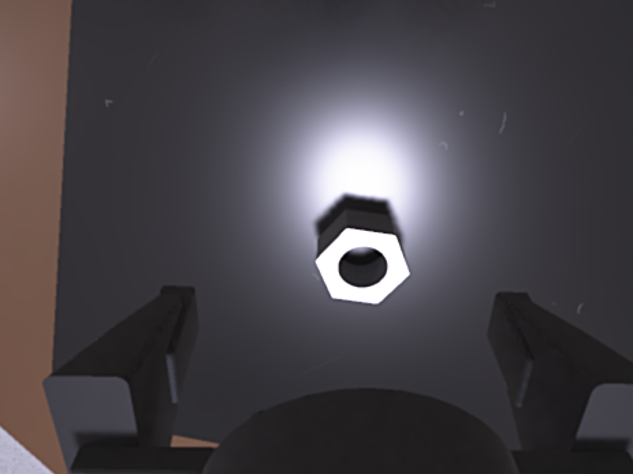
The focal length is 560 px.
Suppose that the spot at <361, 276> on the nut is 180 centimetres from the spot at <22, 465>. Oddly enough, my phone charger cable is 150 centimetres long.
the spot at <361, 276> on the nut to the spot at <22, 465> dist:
180 centimetres
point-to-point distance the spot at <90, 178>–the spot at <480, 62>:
23 centimetres
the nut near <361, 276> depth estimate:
34 centimetres
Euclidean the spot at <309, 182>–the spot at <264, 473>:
24 centimetres
